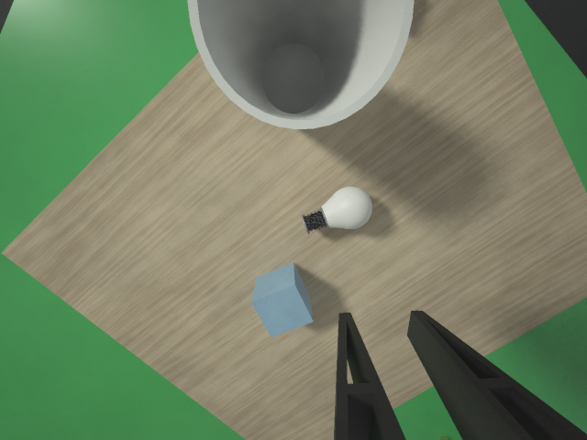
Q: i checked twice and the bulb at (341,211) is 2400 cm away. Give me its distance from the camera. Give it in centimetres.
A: About 18.3 cm, going by the photo. Is 2400 cm a typo?
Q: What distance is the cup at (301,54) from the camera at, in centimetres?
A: 17.5 cm.
